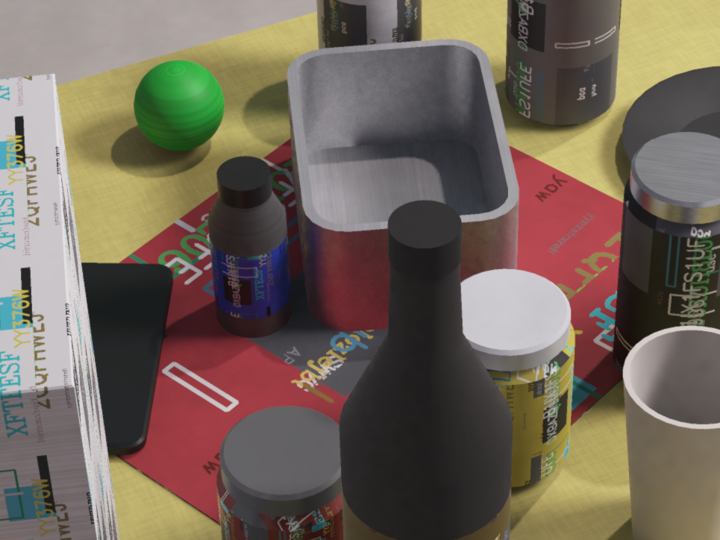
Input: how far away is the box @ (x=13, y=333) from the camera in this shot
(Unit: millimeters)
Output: 881 mm
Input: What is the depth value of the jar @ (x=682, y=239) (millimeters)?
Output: 1185 mm
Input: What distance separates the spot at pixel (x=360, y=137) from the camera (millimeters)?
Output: 1433 mm
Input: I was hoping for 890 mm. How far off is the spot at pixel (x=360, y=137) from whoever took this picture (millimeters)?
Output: 1433 mm
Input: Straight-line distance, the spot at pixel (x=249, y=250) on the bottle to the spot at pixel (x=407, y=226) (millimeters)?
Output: 353 mm
